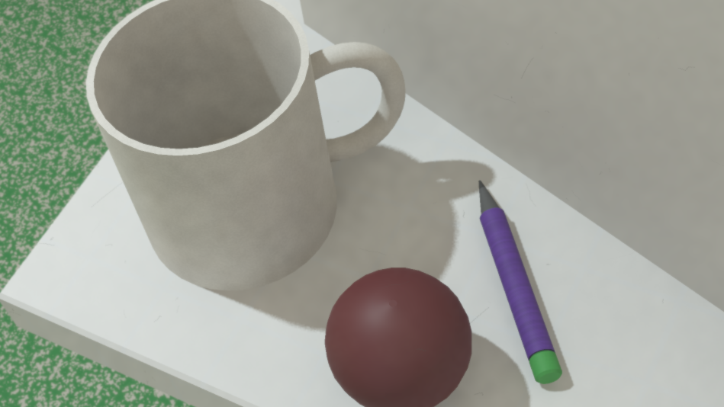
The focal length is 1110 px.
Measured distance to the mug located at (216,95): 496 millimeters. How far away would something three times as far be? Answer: 1488 millimeters
